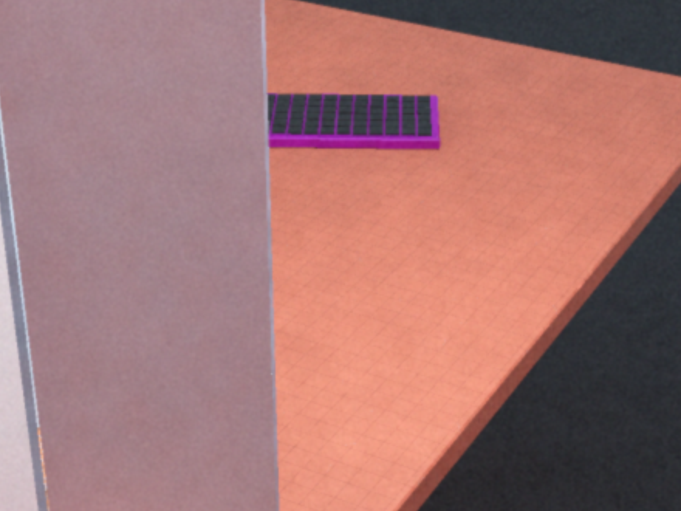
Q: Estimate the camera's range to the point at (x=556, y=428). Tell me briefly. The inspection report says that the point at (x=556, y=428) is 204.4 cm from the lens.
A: Depth: 204.4 cm.
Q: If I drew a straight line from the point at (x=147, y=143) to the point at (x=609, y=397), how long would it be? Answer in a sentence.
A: It comes to 143.9 cm.
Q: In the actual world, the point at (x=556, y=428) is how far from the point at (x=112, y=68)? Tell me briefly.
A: 139.6 cm
